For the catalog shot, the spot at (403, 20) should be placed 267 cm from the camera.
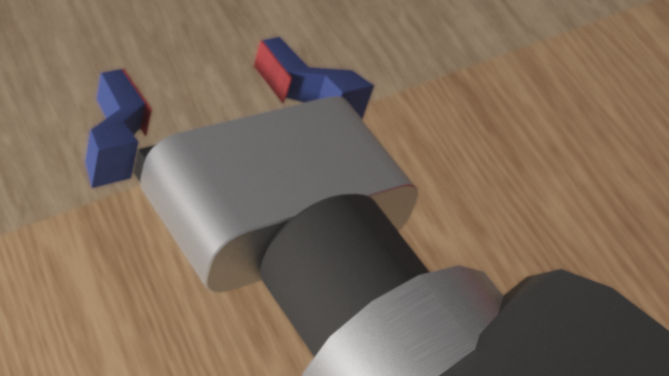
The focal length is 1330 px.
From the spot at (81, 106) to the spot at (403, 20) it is 57 cm.
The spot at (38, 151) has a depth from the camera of 219 cm.
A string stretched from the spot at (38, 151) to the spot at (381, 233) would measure 178 cm.
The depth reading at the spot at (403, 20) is 233 cm.
